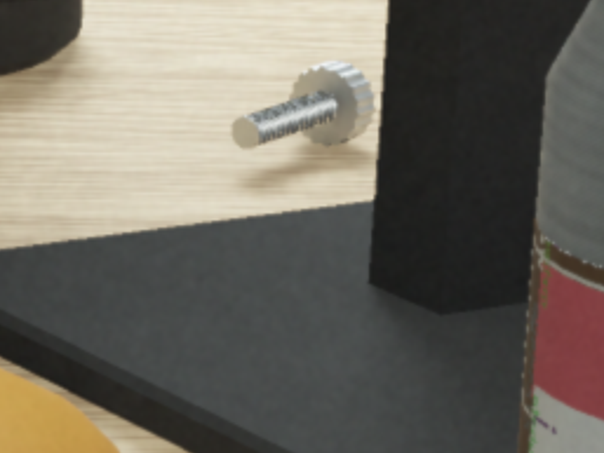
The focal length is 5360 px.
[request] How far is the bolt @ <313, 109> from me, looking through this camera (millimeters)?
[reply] 1246 mm
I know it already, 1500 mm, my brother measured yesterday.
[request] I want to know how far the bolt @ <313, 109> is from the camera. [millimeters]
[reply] 1500 mm
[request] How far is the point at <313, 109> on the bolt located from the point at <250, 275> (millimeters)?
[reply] 166 mm
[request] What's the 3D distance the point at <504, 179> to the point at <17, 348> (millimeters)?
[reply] 128 mm
